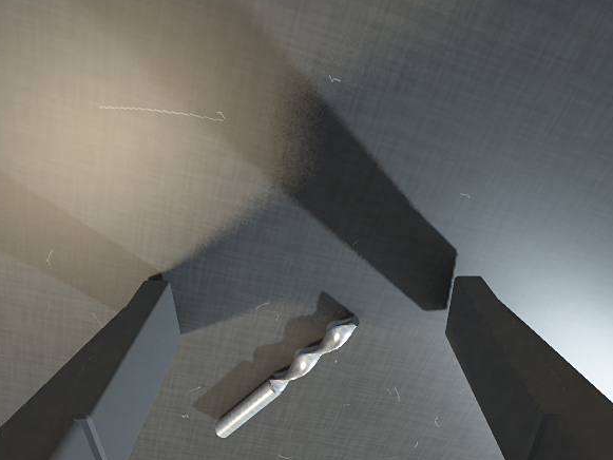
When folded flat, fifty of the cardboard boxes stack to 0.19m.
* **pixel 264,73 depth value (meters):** 0.08
